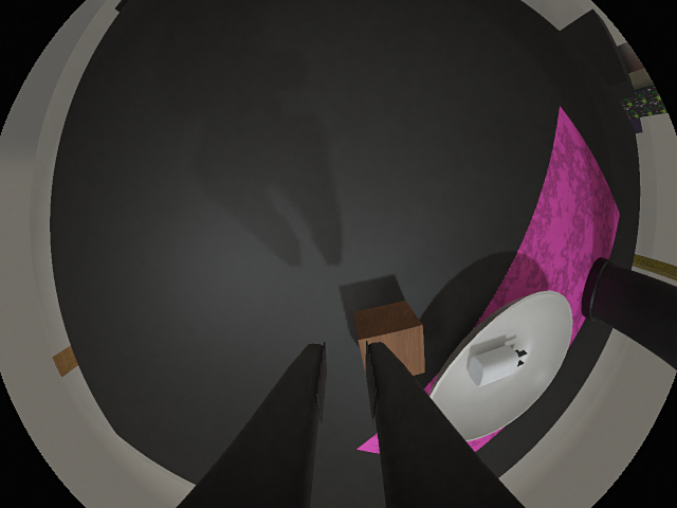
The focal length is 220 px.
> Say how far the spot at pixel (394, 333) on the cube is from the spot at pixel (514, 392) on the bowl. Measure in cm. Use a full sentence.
The spot at pixel (394, 333) on the cube and the spot at pixel (514, 392) on the bowl are 20.9 centimeters apart.
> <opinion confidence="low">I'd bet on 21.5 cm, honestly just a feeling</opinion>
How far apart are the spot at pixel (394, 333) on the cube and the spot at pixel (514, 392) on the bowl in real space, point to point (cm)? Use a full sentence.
The Euclidean distance from the spot at pixel (394, 333) on the cube to the spot at pixel (514, 392) on the bowl measures 20.9 centimeters.
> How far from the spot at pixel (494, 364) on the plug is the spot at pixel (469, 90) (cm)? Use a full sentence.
As the crow flies, the spot at pixel (494, 364) on the plug to the spot at pixel (469, 90) is 23.8 centimeters.
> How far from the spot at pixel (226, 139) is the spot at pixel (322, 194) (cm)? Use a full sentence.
As the crow flies, the spot at pixel (322, 194) to the spot at pixel (226, 139) is 8.9 centimeters.
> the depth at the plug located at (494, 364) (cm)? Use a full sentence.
The distance from the camera to the plug located at (494, 364) is 14.6 centimeters.
